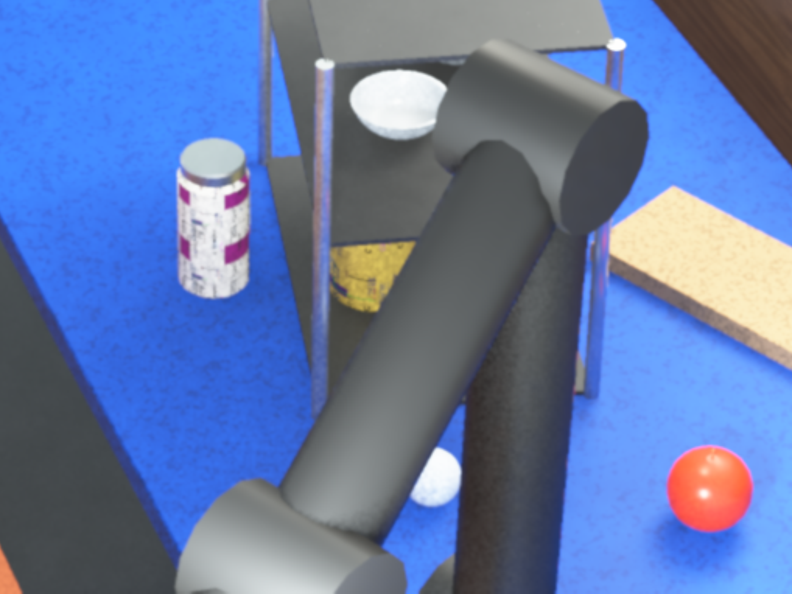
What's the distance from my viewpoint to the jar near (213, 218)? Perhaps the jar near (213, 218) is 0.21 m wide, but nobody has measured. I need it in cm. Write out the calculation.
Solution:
True span ≈ 6.4 cm
Endpoints: (178, 218), (248, 218)
Span in the image = 248 - 178 = 70 px
Focal length ≈ 3750 px
Depth = focal length × true span / span in the image = 3750 × 6.4 / 70 = 342.9 cm
